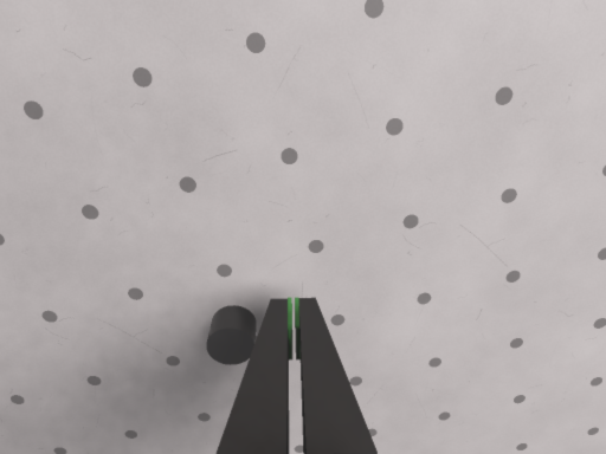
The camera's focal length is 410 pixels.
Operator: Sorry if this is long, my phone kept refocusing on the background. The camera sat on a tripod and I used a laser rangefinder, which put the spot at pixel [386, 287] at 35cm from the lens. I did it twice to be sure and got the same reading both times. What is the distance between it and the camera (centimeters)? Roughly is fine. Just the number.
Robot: 35
